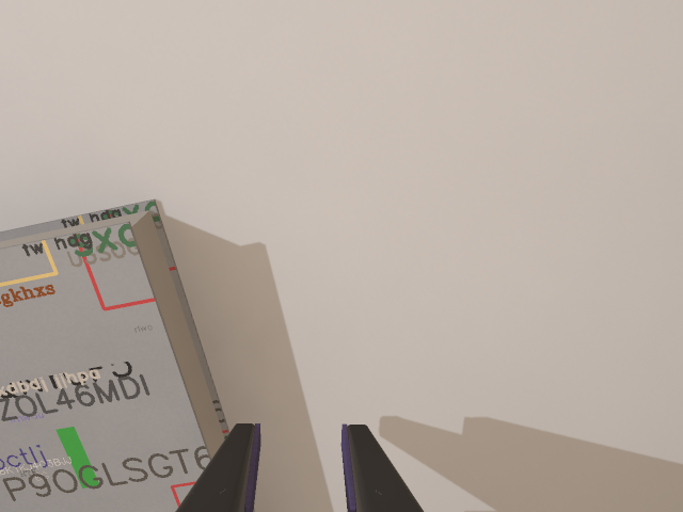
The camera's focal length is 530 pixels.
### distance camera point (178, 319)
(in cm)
approx. 12 cm

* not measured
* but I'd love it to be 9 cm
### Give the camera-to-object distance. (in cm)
approx. 12 cm

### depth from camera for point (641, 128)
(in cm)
approx. 11 cm

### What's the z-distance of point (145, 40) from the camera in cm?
approx. 10 cm

